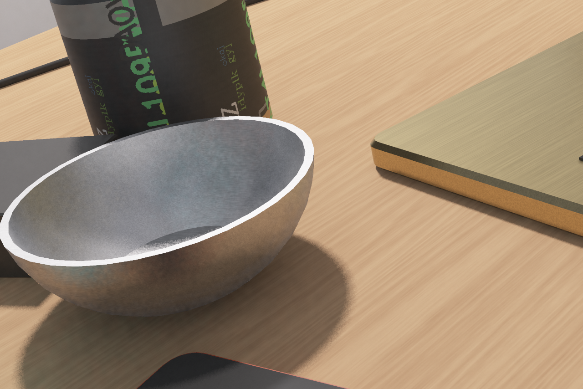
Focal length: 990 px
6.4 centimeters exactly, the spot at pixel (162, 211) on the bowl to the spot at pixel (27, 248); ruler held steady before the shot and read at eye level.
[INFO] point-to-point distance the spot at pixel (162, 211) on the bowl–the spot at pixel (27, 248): 6.4 centimeters.
